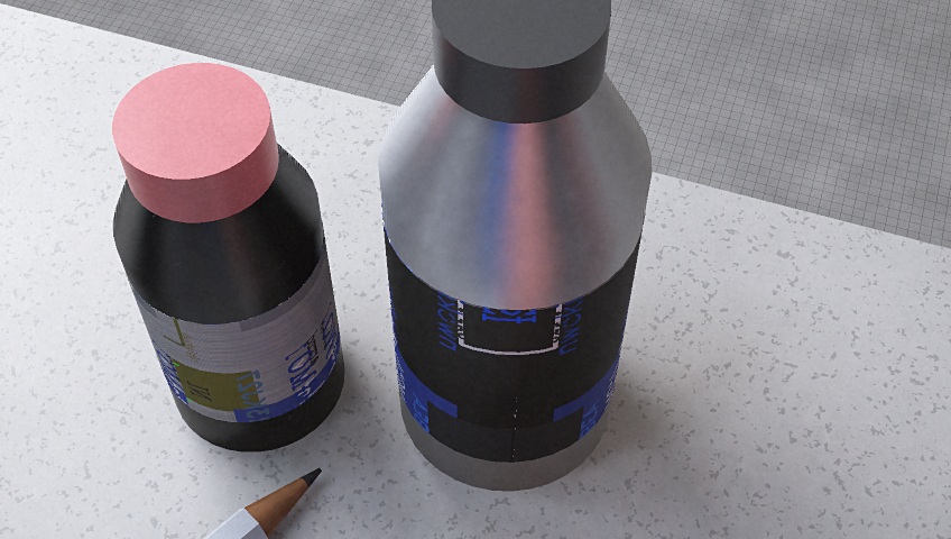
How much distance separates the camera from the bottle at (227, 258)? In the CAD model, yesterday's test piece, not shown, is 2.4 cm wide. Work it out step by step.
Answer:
True size ~ 4.1 cm
Edges: (133, 290), (322, 221)
Apparent size = sqrt((322 - 133)**2 + (290 - 221)**2) = 201 px
Focal length ~ 1270 px
Depth = focal length * true size / apparent size = 1270 * 4.1 / 201 = 25.9 cm
